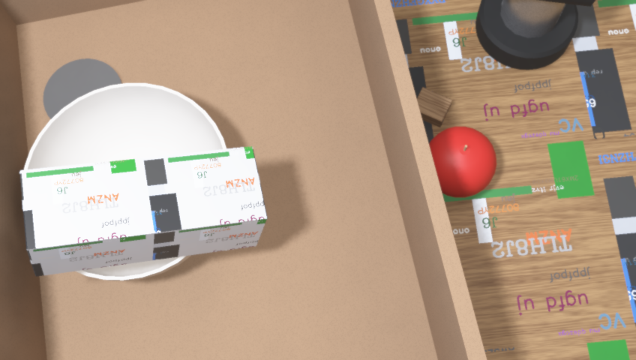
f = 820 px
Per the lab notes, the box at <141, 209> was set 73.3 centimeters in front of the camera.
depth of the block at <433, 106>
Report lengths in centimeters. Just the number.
93.9
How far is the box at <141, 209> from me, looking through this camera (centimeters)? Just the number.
73.3
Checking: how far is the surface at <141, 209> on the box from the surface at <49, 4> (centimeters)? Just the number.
38.2
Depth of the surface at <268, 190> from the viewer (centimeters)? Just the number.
92.7
